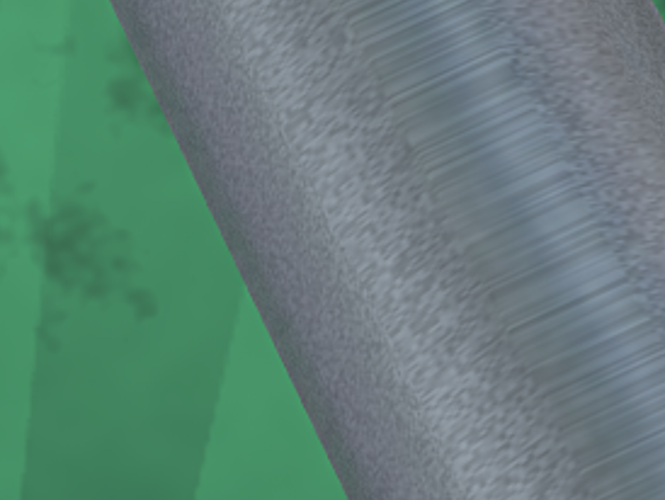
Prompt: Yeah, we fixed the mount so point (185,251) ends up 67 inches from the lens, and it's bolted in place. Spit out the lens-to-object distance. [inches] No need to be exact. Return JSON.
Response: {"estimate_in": 67}

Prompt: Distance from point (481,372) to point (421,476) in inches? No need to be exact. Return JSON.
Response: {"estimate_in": 1}

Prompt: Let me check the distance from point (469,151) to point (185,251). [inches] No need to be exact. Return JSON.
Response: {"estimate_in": 37}

